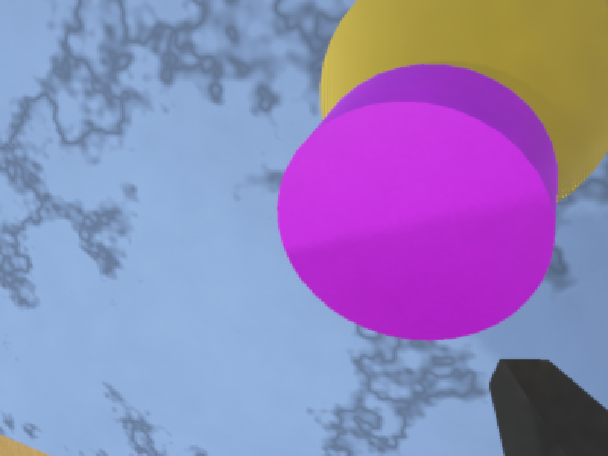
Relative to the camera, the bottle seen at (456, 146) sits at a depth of 2.6 inches.
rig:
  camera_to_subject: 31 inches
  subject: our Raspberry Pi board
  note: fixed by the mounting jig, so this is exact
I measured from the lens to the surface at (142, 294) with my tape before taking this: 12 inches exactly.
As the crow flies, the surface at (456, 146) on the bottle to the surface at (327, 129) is 0.5 inches.
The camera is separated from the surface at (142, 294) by 12 inches.
